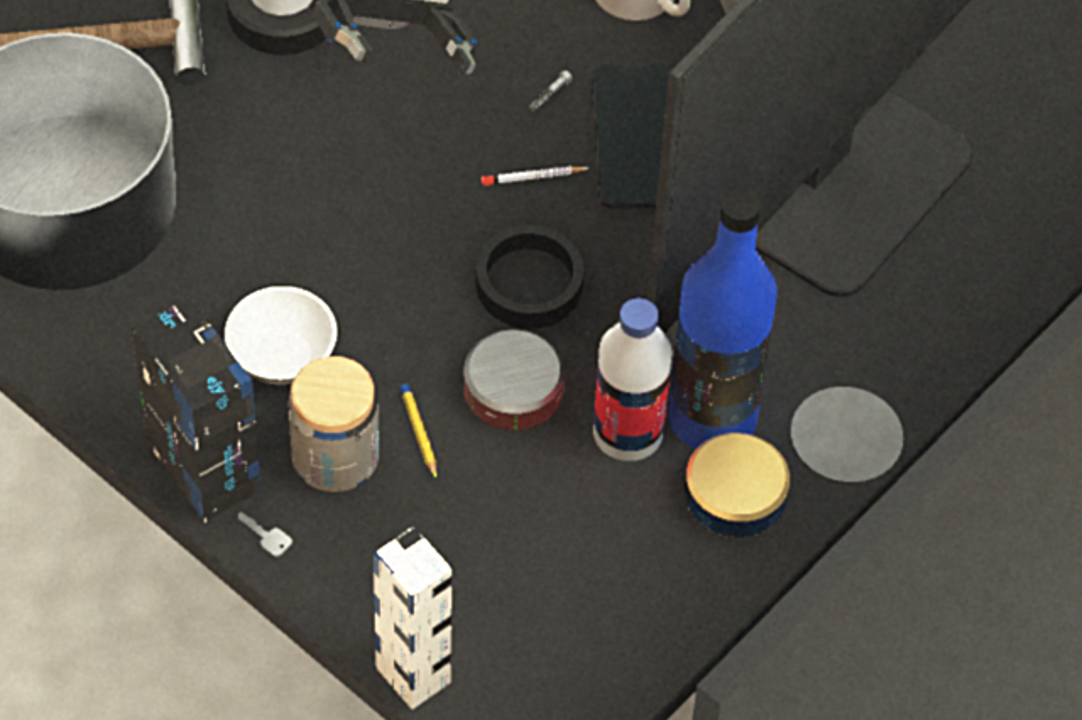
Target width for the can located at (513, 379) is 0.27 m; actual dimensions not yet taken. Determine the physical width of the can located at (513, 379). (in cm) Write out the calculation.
Depth: about 263.1 cm
Opposite edges: (464, 380), (563, 380)
Span in pixels = 563 - 464 = 99 px
Focal length: about 3120 px
Actual span = depth * span in pixels / focal length = 263.1 * 99 / 3120 = 8.3 cm
